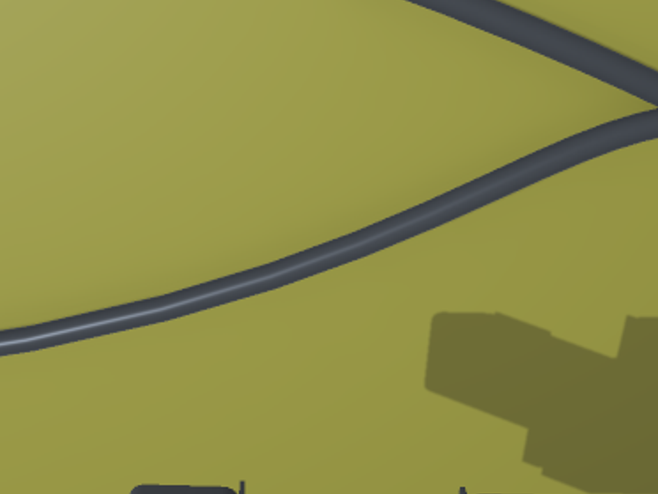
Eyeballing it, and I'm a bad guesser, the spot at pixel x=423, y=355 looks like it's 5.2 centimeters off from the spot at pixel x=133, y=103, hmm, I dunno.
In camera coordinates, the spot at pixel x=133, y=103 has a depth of 15.9 centimeters.
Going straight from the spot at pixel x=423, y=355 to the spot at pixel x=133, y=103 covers 8.9 centimeters.
